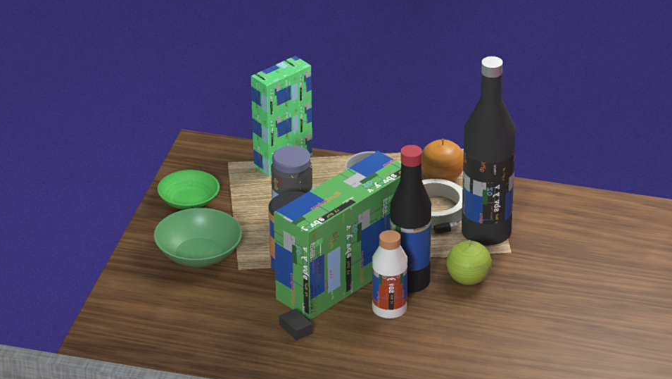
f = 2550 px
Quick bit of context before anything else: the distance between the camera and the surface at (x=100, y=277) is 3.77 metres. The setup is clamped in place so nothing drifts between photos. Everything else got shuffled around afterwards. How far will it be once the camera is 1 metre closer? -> 2.77 metres
